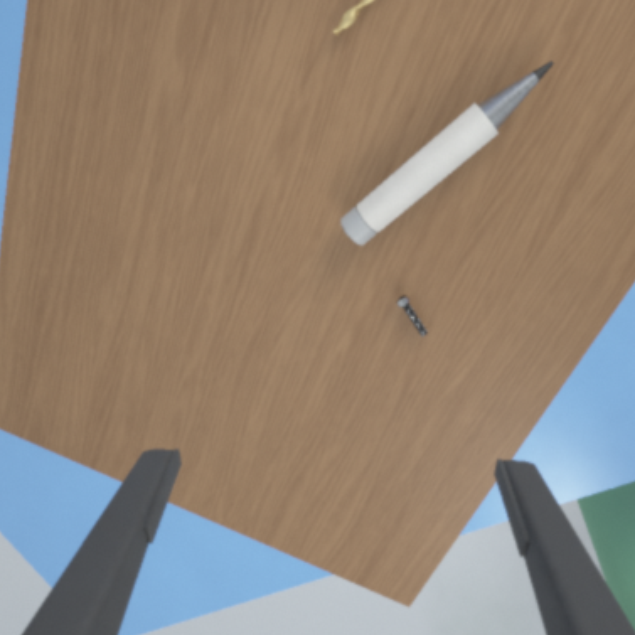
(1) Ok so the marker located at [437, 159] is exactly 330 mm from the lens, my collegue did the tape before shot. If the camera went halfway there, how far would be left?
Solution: 165 mm
